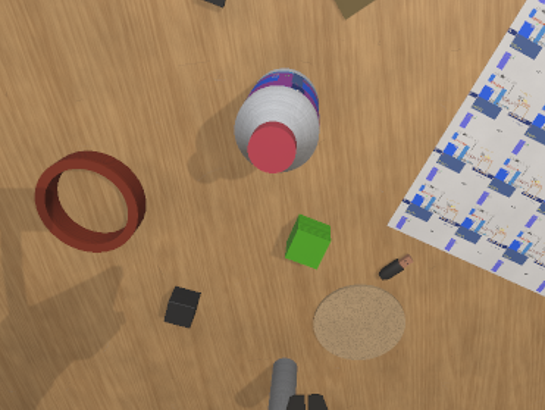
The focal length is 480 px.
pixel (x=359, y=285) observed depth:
48.4 cm
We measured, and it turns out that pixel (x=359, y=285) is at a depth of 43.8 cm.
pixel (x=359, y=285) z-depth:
43.8 cm
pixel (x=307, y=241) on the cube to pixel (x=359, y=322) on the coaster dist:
11.7 cm
